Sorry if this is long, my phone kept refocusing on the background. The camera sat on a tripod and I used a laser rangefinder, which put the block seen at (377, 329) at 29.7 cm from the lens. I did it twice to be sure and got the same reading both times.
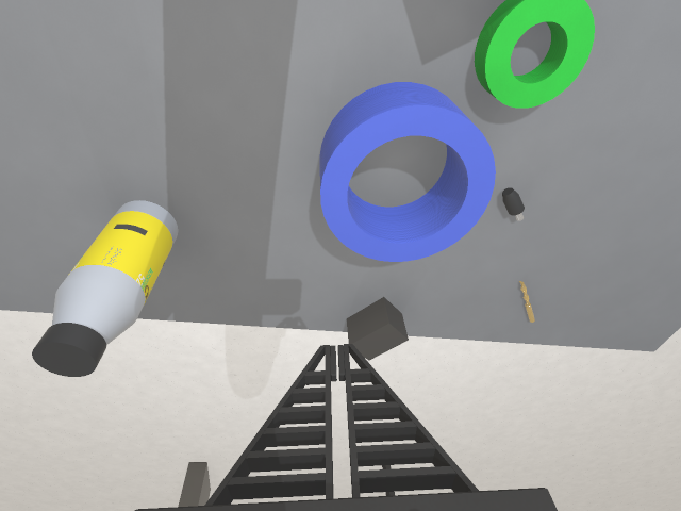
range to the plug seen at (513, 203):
25.2 cm
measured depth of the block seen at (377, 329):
29.7 cm
